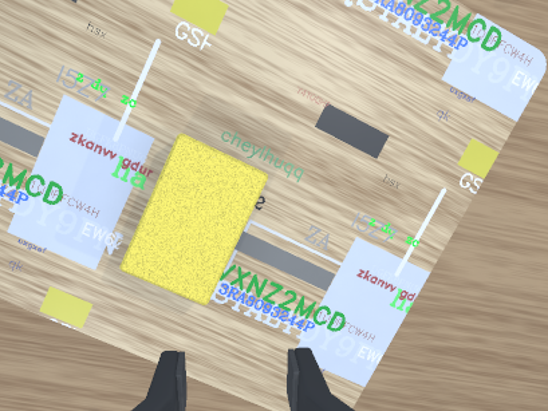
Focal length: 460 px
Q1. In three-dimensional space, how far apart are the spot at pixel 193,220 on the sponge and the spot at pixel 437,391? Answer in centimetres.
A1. 26.6 cm

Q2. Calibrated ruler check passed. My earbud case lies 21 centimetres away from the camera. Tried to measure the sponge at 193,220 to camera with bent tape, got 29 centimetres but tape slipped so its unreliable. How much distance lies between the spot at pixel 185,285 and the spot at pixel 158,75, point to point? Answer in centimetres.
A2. 15.4 cm

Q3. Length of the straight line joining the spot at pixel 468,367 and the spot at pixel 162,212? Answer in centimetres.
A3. 29.6 cm

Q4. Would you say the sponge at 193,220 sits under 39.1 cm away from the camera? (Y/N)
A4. Y

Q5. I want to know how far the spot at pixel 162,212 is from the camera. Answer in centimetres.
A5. 31.4 cm

